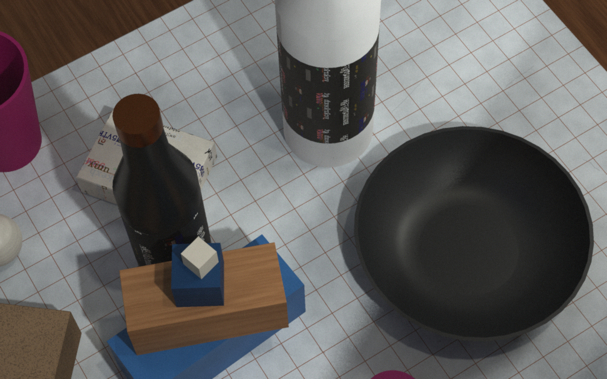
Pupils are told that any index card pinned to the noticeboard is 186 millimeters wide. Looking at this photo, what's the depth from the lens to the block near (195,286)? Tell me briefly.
I'd say 810 millimeters.
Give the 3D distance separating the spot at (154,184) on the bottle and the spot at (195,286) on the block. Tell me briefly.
About 74 millimeters.
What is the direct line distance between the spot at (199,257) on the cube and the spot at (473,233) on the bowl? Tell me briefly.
It's about 266 millimeters.
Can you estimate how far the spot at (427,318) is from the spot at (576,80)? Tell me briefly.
The distance is about 269 millimeters.
